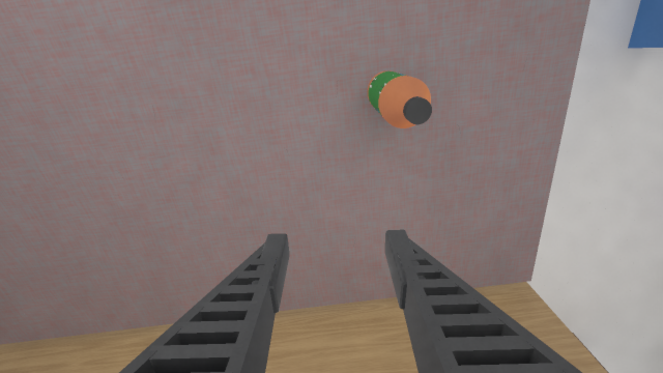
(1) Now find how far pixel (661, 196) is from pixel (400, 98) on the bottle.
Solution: 2269 mm
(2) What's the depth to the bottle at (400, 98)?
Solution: 357 mm
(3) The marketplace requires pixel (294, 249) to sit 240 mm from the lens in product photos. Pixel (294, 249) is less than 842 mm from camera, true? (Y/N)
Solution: Y
